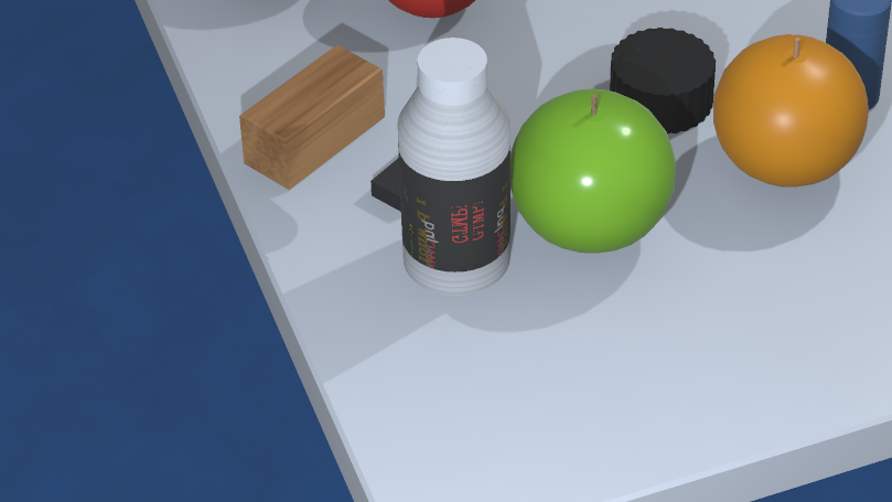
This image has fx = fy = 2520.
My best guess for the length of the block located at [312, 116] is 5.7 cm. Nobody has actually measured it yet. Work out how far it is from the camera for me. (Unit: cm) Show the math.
Actual span ≈ 7.7 cm
Edges: (248, 164), (376, 67)
Span in the image = √((376 - 248)² + (164 - 67)²) = 161 px
Depth = focal length · actual span / span in the image = 2520 · 7.7 / 161 = 120.5 cm
